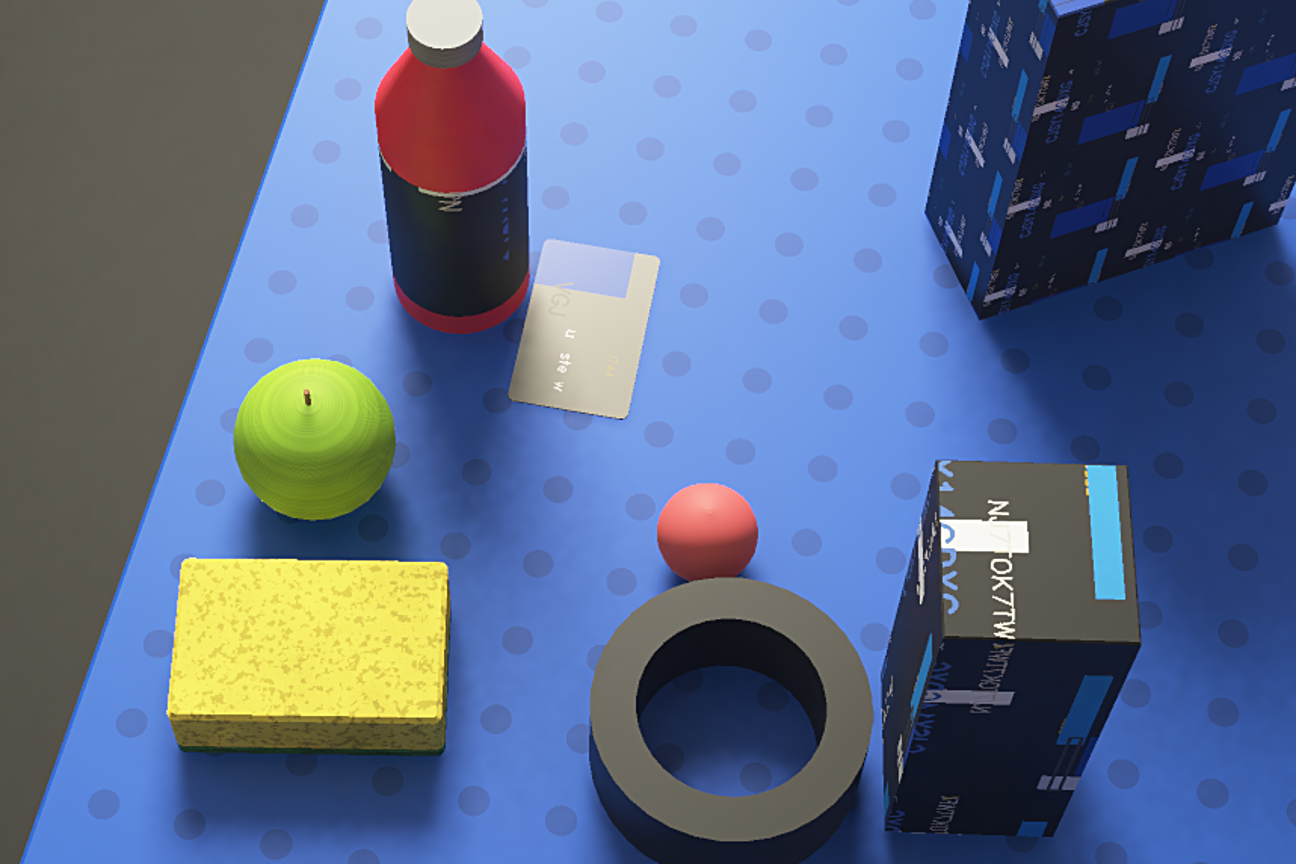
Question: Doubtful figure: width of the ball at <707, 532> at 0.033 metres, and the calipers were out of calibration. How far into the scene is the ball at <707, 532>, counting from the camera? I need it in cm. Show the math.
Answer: Actual size ≈ 4.2 cm
Edges: (657, 532), (757, 532)
Apparent size = 757 - 657 = 100 px
Focal length ≈ 2680 px
Distance = focal length · actual size / apparent size = 2680 · 4.2 / 100 = 112.6 cm
